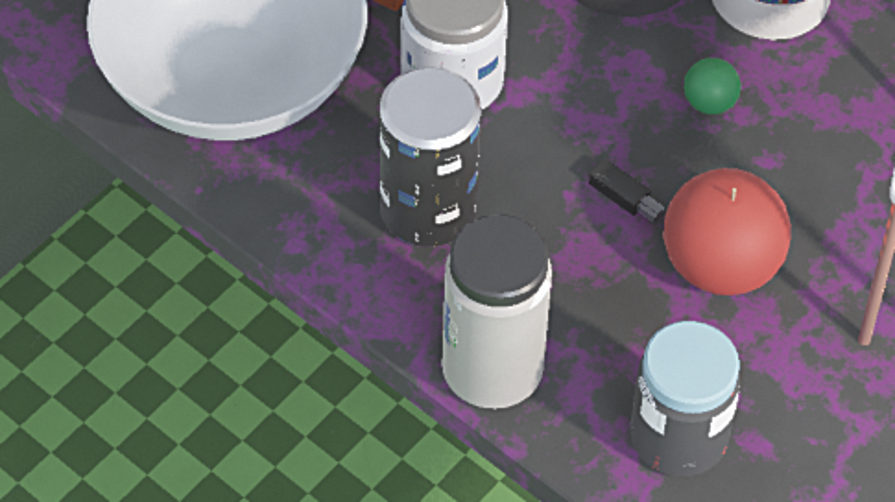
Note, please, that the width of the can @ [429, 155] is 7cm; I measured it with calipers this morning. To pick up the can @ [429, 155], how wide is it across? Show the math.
Physical size ≈ 7.0 cm (as stated)
No estimate is needed, so the answer is 7.0 cm.
